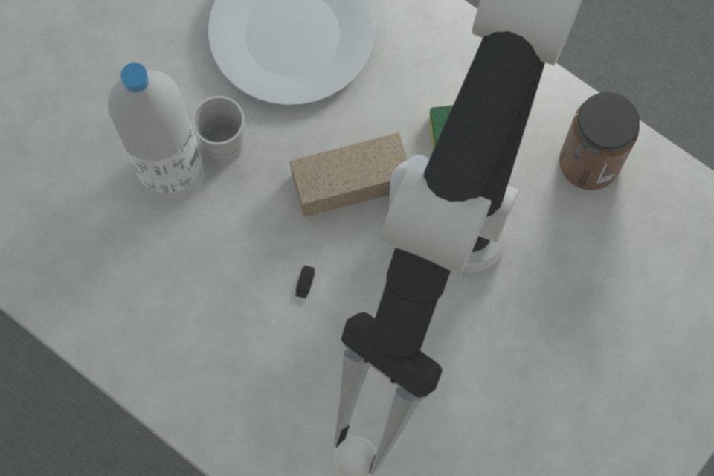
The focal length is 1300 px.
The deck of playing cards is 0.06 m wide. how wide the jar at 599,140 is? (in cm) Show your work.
Distance from the camera ≈ 163.6 cm
Opposite edges: (570, 126), (628, 155)
Span in pixels = √((628 - 570)² + (155 - 126)²) = 65 px
True span = distance from the camera × span in pixels / focal length = 163.6 × 65 / 1300 = 8.2 cm
